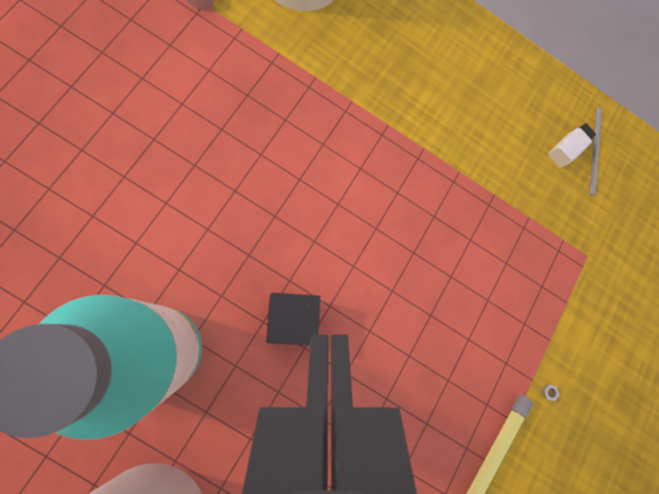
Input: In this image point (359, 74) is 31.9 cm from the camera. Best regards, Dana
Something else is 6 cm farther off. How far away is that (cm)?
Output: 37.9 cm
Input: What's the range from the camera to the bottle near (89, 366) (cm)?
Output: 12 cm
